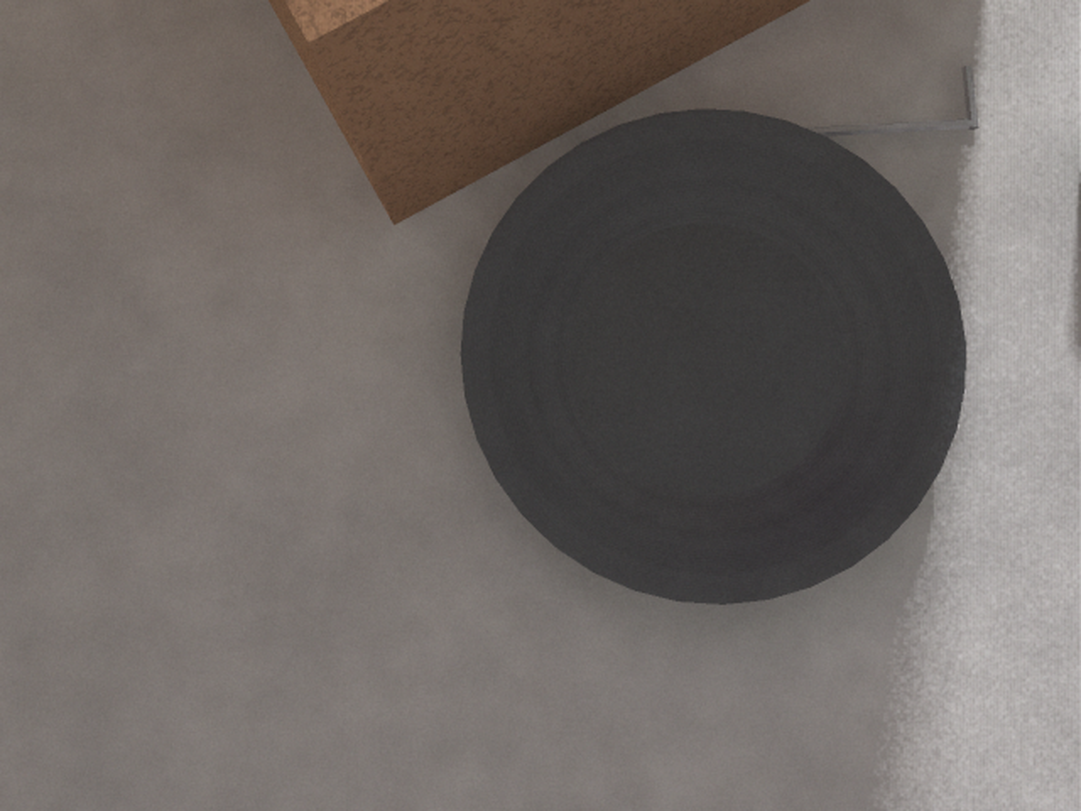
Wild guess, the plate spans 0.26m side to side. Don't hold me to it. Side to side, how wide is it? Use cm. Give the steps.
Depth ≈ 46.0 cm
Opposite edges: (461, 356), (965, 356)
Apparent size = 965 - 461 = 504 px
Focal length ≈ 1160 px
Physical size = depth · apparent size / focal length = 46.0 · 504 / 1160 = 20.0 cm
